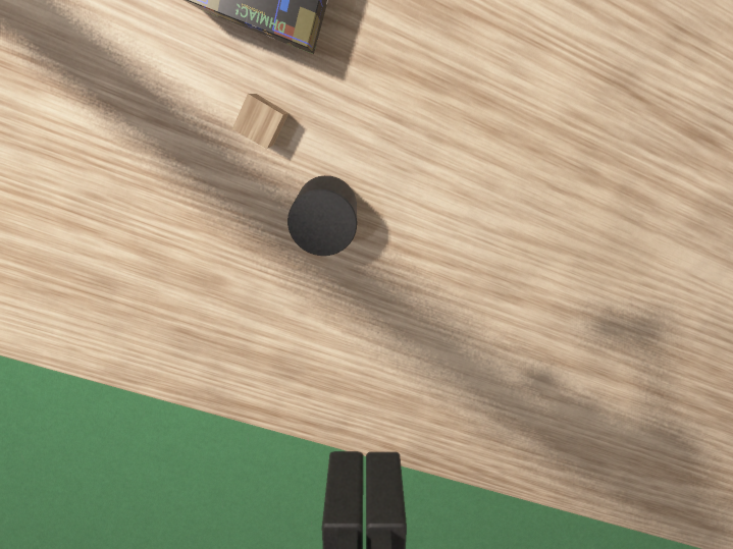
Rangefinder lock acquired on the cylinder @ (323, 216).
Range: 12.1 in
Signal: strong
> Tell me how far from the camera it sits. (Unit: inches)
12.1 in
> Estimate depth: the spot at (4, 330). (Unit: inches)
Roughly 16 in
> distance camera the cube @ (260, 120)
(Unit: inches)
Roughly 12 in
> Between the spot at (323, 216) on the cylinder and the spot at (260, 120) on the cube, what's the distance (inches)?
Roughly 3.4 in
